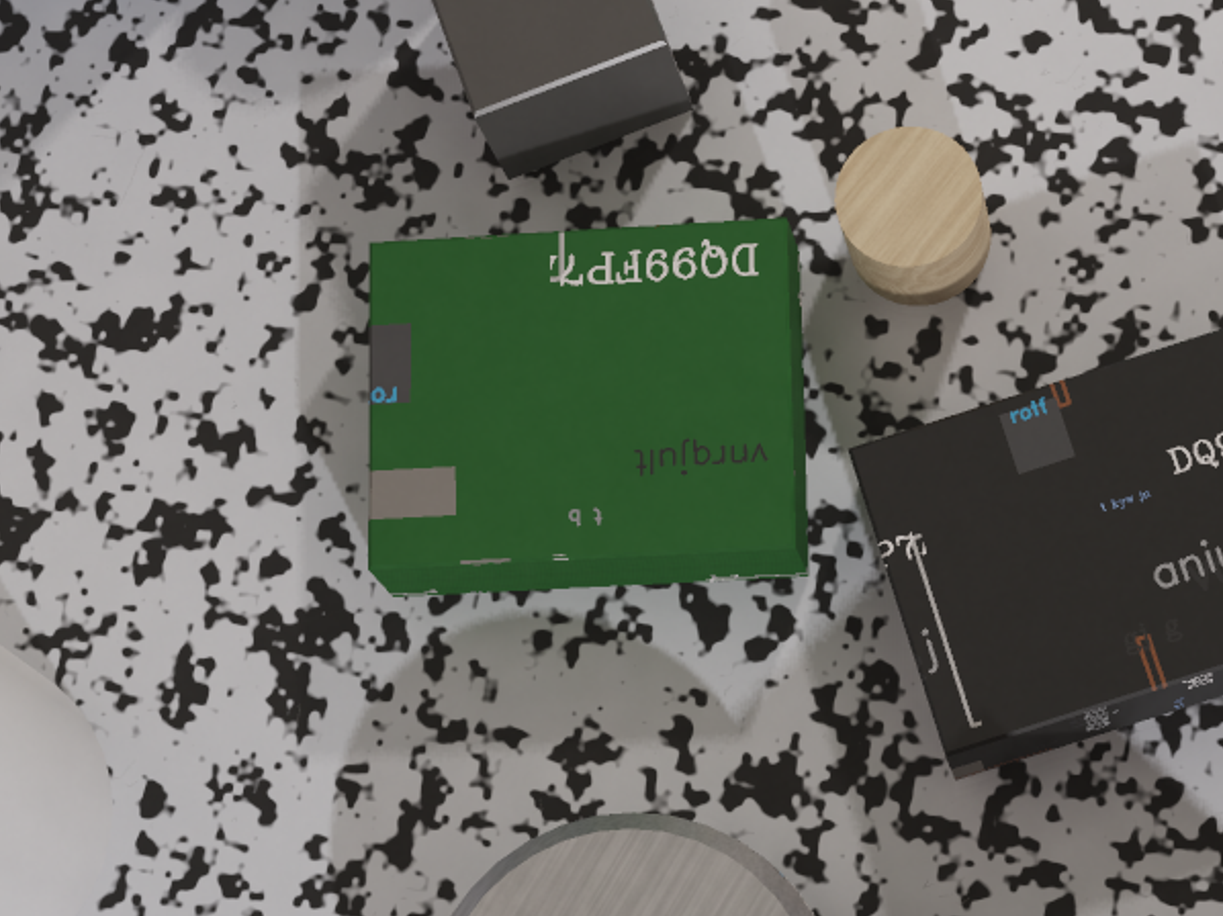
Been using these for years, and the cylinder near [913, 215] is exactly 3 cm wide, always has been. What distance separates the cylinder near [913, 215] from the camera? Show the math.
Real size = 3.0 cm, as given
Endpoints: (845, 239), (983, 193)
Size in pixels = √((983 - 845)² + (239 - 193)²) = 145 px
Focal length ≈ 4170 px
Depth = focal length × real size / size in pixels = 4170 × 3.0 / 145 = 86.3 cm
